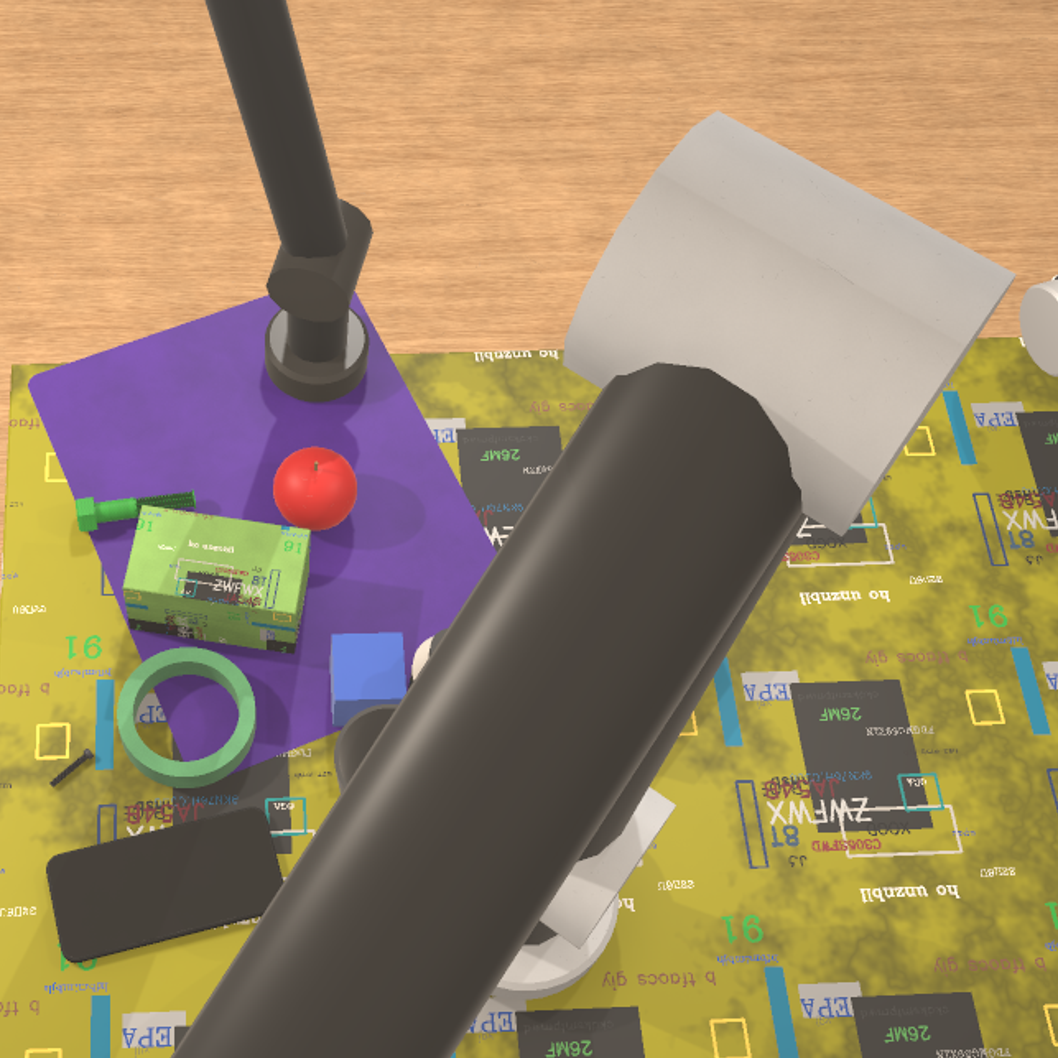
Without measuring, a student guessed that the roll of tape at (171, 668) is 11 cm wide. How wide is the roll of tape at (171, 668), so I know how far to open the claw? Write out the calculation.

Depth ~ 120.7 cm
Edges: (117, 717), (254, 717)
Size in the image = 254 - 117 = 137 px
Focal length ~ 1700 px
Actual size = depth * size in the image / focal length = 120.7 * 137 / 1700 = 9.7 cm
